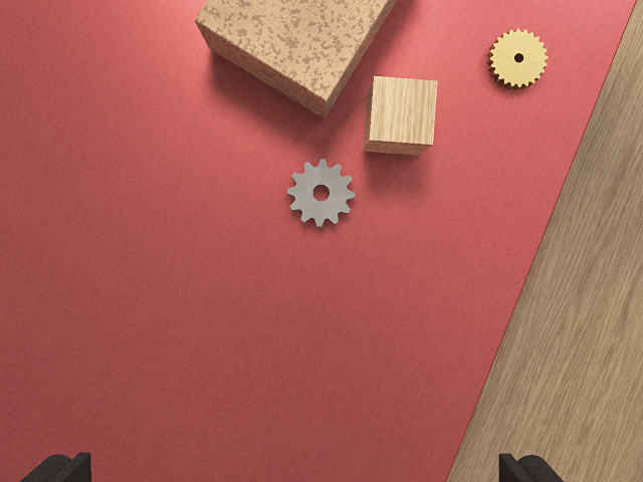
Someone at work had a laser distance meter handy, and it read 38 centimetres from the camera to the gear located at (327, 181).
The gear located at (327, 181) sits 38 centimetres from the camera.
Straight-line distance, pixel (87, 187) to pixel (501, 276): 31.8 centimetres.
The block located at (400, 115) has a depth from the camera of 34.7 centimetres.
